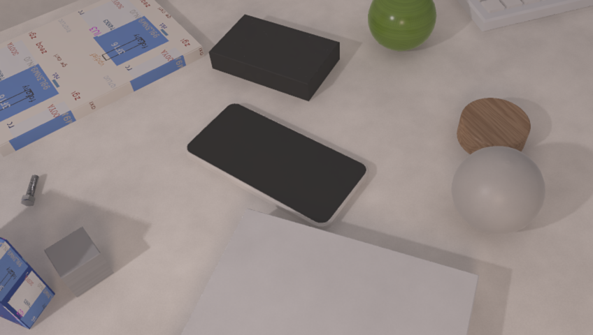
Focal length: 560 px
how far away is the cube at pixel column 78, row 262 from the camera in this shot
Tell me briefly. I'd estimate 374 millimeters.
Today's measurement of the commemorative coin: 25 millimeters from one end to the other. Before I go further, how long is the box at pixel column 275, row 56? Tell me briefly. It measures roughly 108 millimeters.
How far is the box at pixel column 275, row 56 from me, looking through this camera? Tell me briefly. The depth is 504 millimeters.
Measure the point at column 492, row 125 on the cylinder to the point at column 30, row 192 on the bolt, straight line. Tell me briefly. The distance is about 370 millimeters.
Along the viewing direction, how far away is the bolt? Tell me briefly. The bolt sits about 442 millimeters away.
